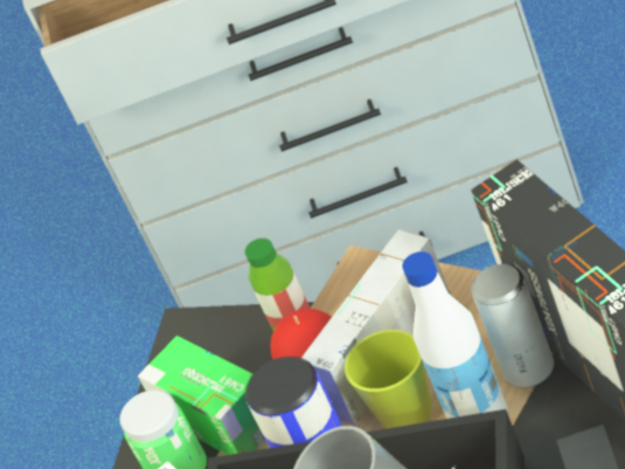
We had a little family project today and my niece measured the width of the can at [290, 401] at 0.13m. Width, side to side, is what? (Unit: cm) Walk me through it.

Real span: about 13.0 cm (given)
There's nothing to calculate: the width is 13.0 cm.
